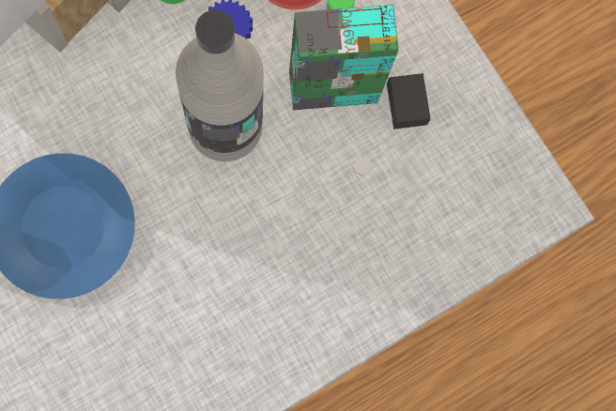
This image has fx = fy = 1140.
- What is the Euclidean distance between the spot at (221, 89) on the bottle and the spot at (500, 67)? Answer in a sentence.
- The distance from the spot at (221, 89) on the bottle to the spot at (500, 67) is 46.6in.
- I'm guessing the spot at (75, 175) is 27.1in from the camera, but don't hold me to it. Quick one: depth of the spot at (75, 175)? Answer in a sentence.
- Measured from the camera, the spot at (75, 175) is 44.6in away.
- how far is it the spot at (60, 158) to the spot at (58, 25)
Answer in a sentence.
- As the crow flies, the spot at (60, 158) to the spot at (58, 25) is 5.2in.
